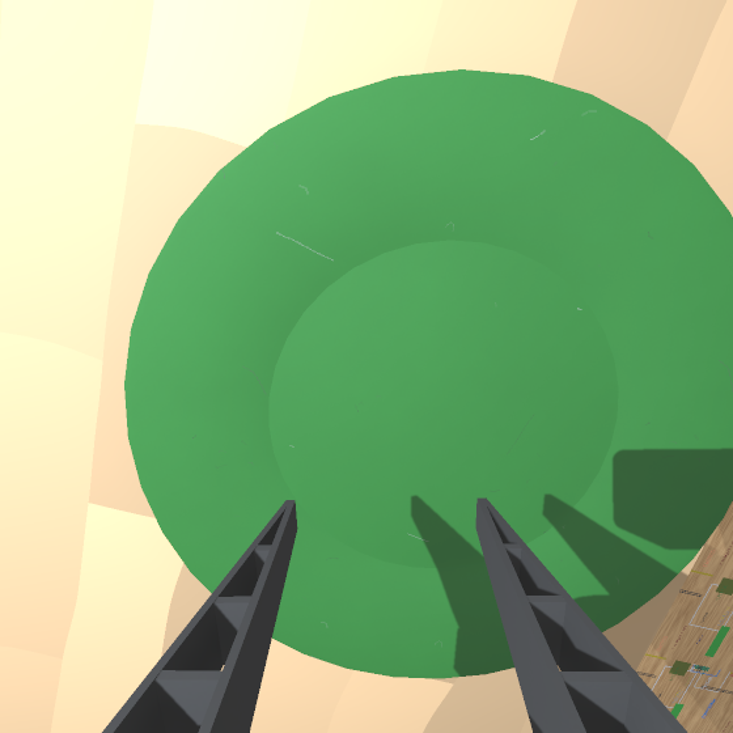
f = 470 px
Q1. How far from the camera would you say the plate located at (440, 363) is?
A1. ~20 centimeters

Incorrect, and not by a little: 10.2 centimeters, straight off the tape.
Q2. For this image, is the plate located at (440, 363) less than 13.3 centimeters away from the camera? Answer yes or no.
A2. yes

